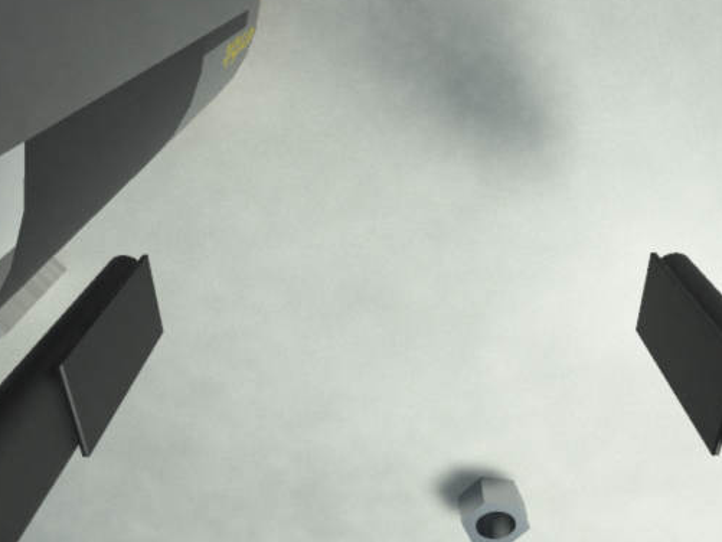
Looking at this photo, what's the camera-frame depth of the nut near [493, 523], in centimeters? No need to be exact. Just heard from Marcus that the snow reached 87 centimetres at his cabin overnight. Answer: 21 centimetres
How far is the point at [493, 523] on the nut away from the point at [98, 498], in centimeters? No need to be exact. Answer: 13 centimetres
